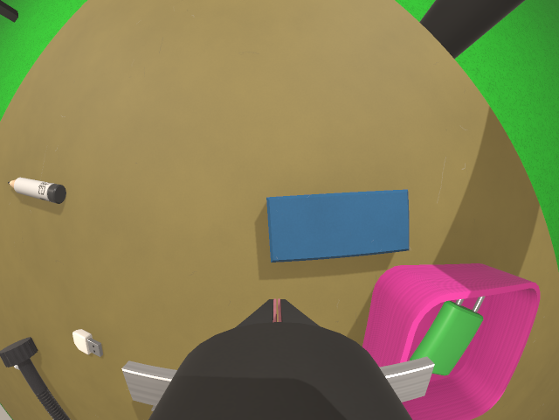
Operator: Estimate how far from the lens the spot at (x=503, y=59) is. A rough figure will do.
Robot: I'd say 72 cm.
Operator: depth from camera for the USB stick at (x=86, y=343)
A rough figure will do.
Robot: About 14 cm from the camera.
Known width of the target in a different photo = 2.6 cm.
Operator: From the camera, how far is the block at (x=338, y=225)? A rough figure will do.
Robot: Its depth is about 12 cm.
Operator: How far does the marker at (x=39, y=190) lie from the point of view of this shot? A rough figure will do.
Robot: 13 cm or so.
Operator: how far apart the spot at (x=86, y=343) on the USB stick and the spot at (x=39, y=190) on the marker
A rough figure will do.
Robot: About 12 cm apart.
